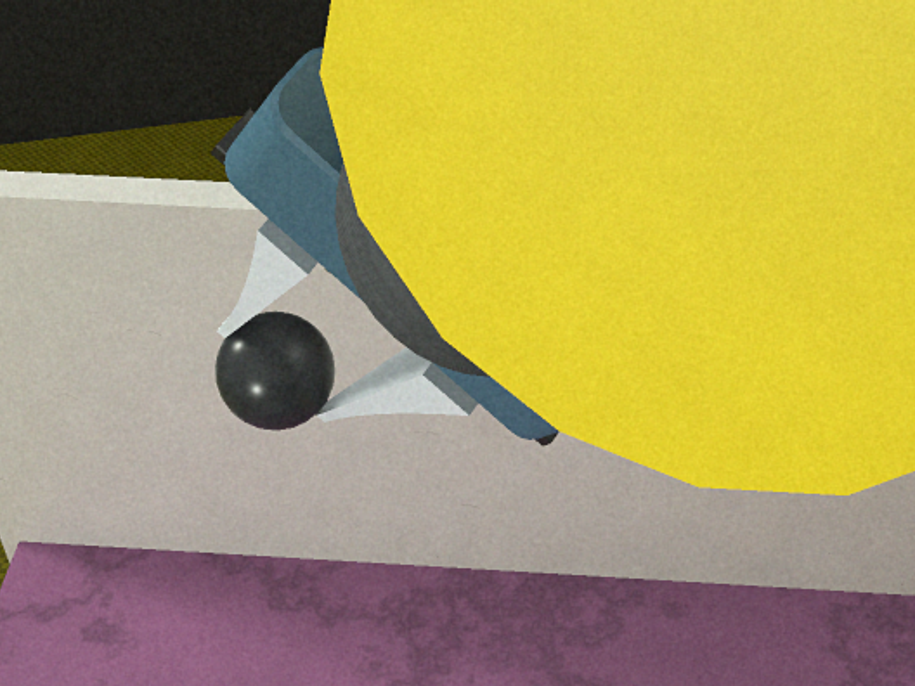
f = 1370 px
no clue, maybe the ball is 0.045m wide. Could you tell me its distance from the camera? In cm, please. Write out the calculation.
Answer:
True size ≈ 3.8 cm
Edge pixels: (229, 406), (322, 337)
Size in the image = √((322 - 229)² + (406 - 337)²) = 116 px
Depth = focal length × true size / size in the image = 1370 × 3.8 / 116 = 44.9 cm
